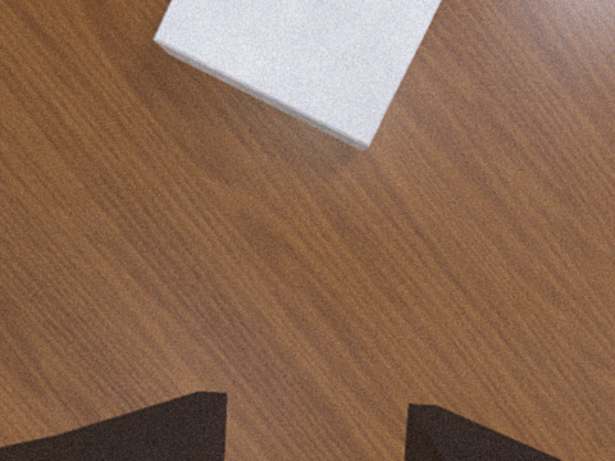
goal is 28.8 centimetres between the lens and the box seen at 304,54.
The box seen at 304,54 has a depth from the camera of 17.6 centimetres.
